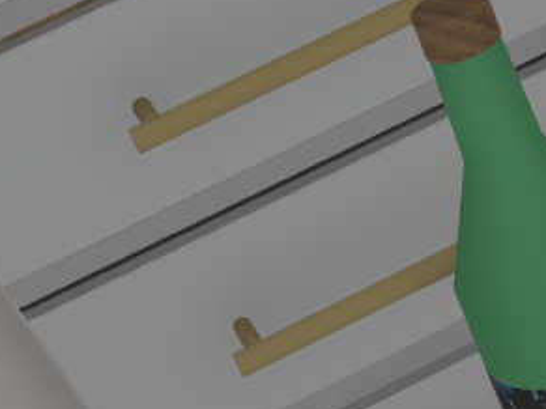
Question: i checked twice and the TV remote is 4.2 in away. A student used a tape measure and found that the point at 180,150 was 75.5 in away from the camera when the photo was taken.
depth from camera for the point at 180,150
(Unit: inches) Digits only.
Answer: 75.5

